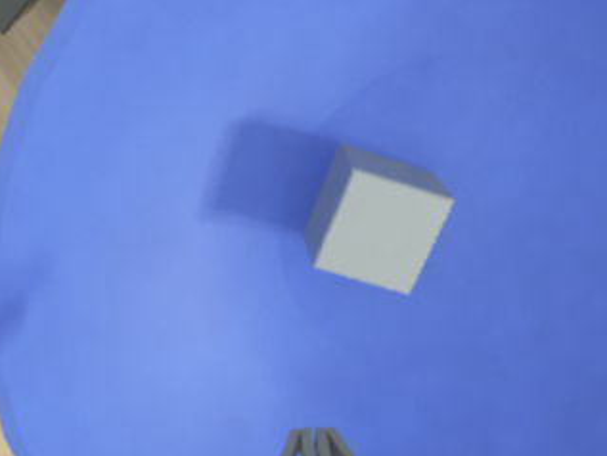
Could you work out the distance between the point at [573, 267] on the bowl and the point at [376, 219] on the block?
about 58 millimetres
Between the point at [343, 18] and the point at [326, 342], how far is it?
about 76 millimetres
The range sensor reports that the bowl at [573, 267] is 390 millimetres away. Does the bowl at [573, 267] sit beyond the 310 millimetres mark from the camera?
yep
